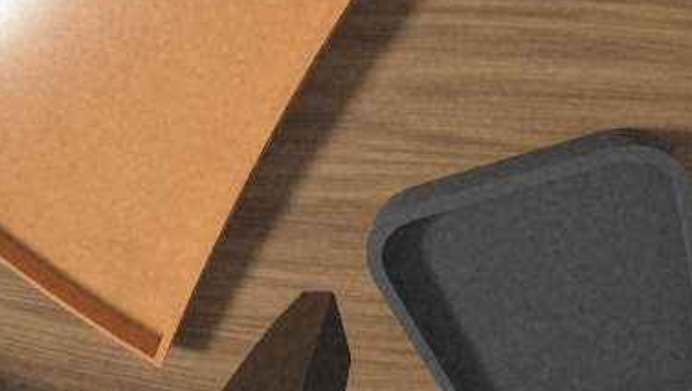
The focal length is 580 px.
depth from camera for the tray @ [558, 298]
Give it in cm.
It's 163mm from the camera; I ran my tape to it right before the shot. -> It's 16.3 centimetres away.
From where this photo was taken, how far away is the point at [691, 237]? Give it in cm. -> The camera is 13.4 centimetres from the point at [691, 237].
